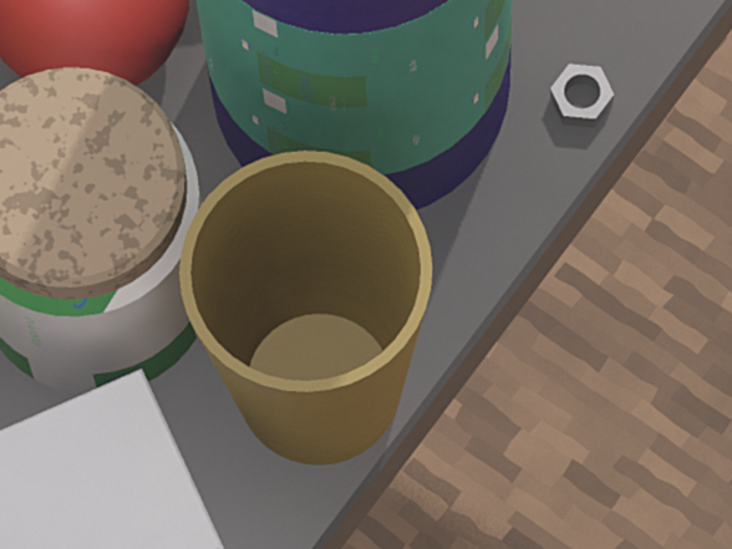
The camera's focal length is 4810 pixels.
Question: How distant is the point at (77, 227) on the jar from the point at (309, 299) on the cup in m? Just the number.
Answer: 0.1

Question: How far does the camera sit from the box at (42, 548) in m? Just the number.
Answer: 1.3

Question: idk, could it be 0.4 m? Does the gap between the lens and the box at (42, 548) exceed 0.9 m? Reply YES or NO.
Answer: YES

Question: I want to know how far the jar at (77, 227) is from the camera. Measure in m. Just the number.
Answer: 1.3

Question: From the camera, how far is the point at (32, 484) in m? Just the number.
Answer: 1.3

